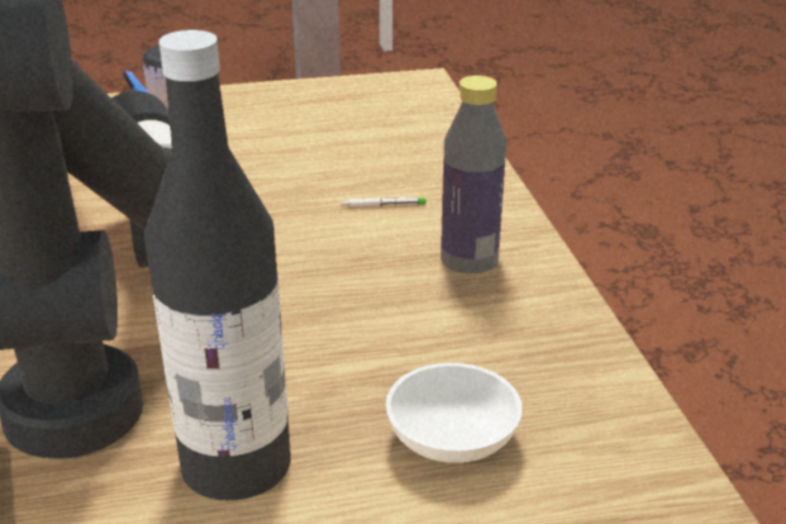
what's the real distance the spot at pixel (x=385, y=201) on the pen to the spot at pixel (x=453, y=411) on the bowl 323 mm.
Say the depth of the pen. 1012 mm.
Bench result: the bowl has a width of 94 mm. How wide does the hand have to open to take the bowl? 94 mm.
